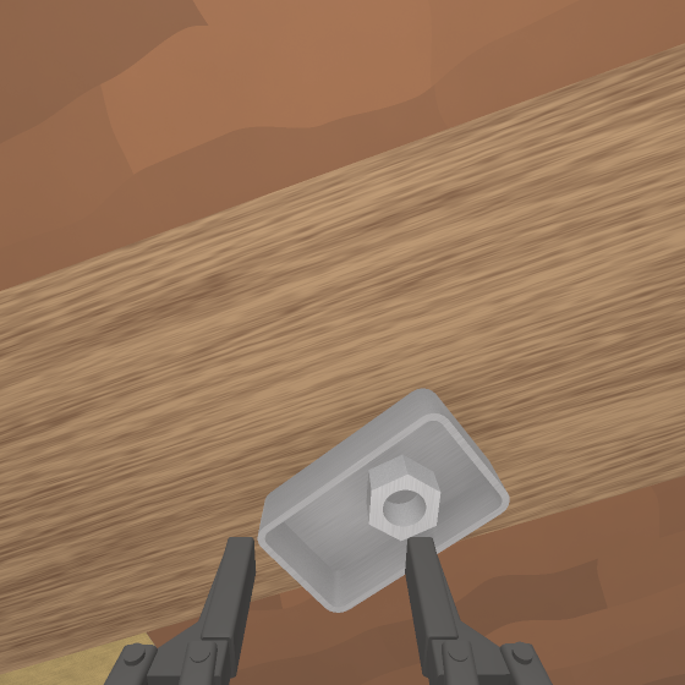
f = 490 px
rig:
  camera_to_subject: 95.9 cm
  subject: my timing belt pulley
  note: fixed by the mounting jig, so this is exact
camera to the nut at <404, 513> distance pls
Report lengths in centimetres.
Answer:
Approx. 28.5 cm.
